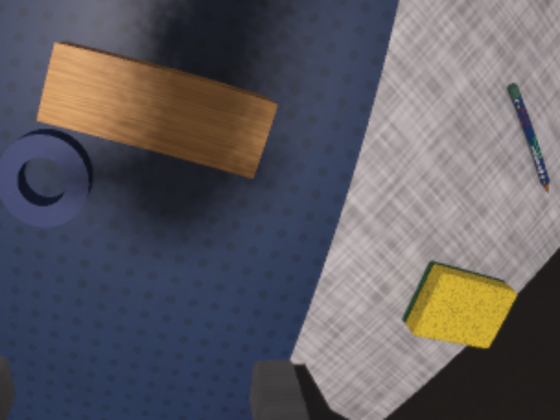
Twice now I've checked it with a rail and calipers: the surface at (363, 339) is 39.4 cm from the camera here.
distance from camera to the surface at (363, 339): 39.4 cm
